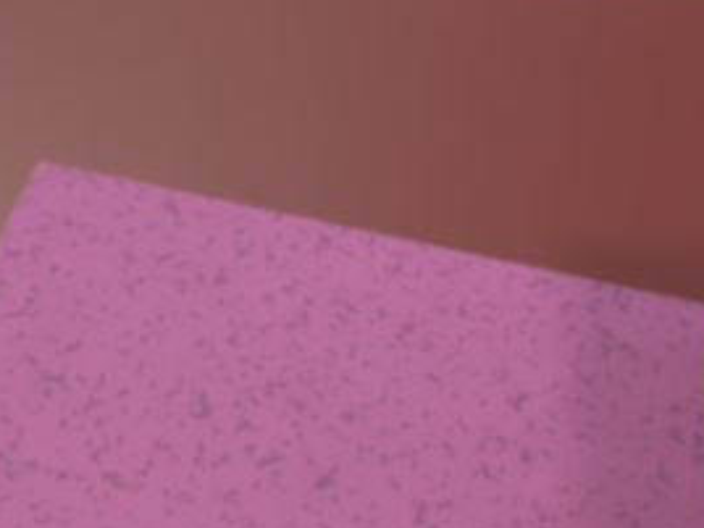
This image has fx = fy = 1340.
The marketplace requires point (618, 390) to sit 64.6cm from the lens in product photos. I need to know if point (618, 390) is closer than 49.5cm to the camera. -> Yes
